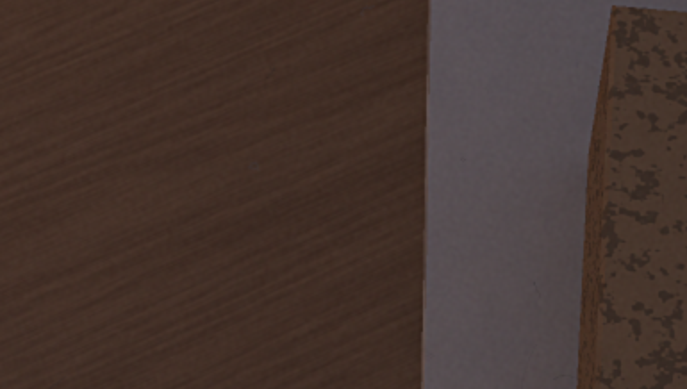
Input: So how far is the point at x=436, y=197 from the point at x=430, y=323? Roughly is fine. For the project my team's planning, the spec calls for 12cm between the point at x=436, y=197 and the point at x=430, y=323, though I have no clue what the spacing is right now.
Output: approximately 3cm
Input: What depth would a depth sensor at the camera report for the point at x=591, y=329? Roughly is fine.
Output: approximately 52cm
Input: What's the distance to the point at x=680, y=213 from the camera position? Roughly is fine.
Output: approximately 52cm
